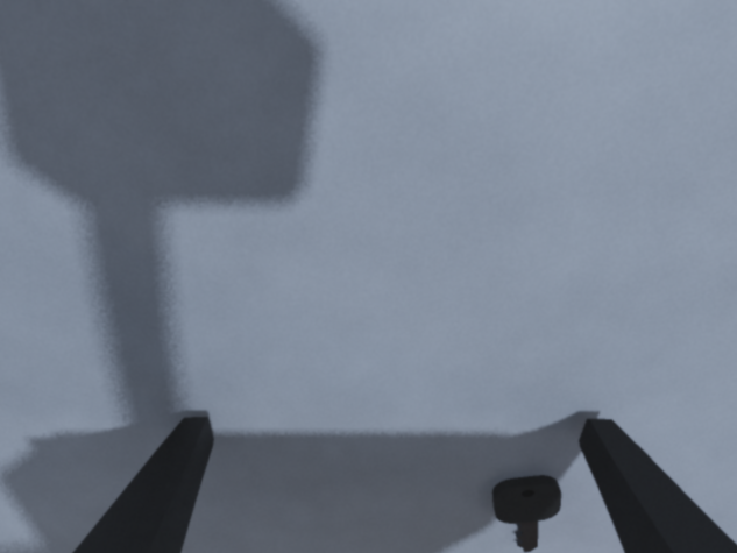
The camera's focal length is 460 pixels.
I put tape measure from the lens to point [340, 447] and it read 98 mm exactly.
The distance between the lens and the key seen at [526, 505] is 107 mm.
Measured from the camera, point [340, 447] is 98 mm away.
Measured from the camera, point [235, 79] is 58 mm away.
